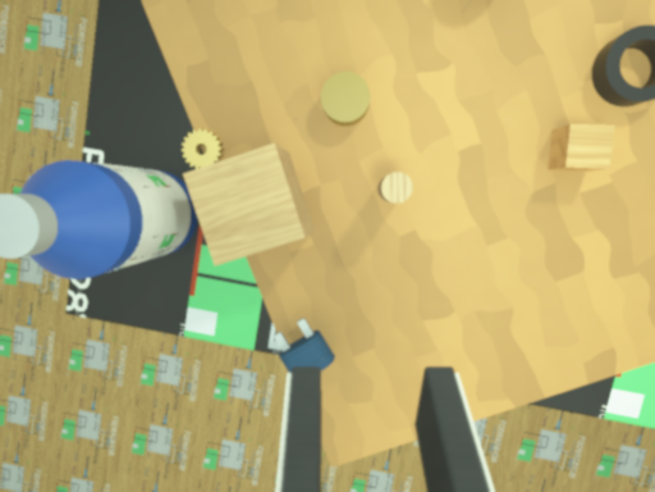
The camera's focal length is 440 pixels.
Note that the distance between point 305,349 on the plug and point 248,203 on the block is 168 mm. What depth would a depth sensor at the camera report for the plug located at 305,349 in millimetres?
The camera is 463 mm from the plug located at 305,349.

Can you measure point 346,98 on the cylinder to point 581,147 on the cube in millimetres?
Straight line: 228 mm.

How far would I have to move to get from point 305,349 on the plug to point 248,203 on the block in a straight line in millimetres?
Straight line: 168 mm.

